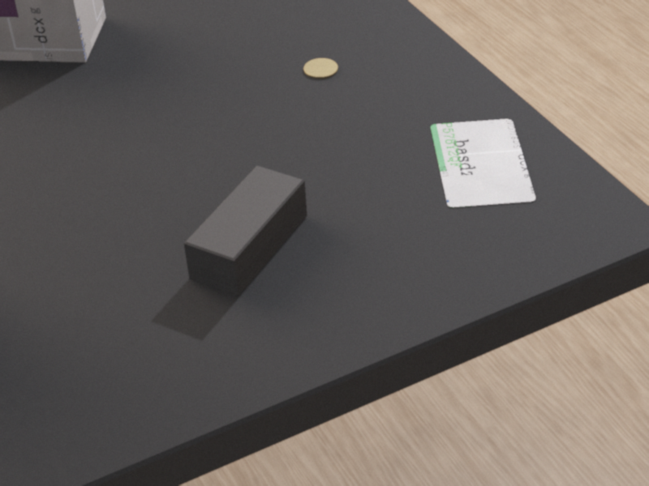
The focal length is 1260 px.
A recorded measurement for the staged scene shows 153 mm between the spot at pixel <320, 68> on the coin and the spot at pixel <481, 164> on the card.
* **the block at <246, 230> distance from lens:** 714 mm
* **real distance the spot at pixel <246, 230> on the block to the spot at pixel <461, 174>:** 155 mm
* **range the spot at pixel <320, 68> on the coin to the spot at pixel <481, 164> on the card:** 153 mm
